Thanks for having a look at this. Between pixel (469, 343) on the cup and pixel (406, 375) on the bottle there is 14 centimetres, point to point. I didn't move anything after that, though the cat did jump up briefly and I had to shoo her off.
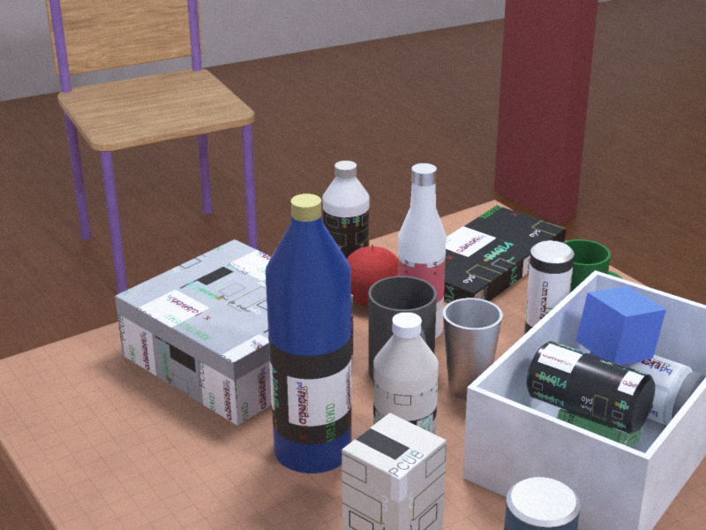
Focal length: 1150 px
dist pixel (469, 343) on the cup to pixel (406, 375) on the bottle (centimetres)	14
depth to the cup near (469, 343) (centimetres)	121
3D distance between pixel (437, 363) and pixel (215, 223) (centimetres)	212
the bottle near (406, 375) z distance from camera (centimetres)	109
